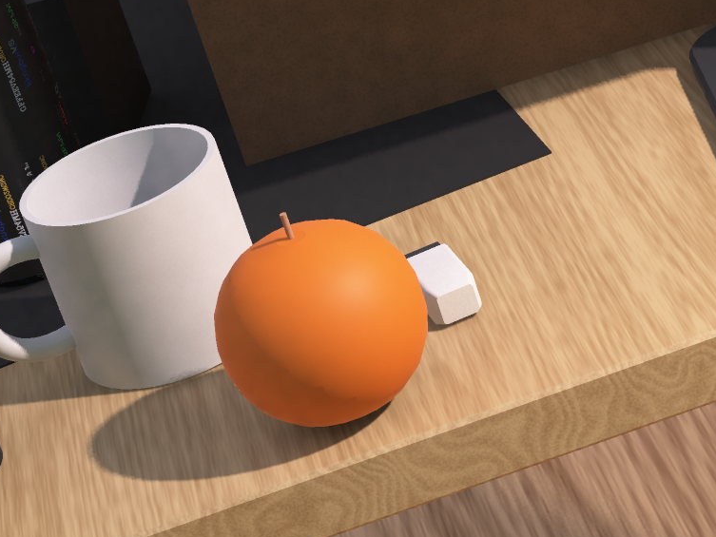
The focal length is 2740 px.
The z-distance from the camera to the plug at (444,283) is 105.7 cm.
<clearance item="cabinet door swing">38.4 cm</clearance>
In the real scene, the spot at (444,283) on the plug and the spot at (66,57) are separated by 29.2 cm, point to point.
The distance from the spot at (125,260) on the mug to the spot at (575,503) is 117.5 cm.
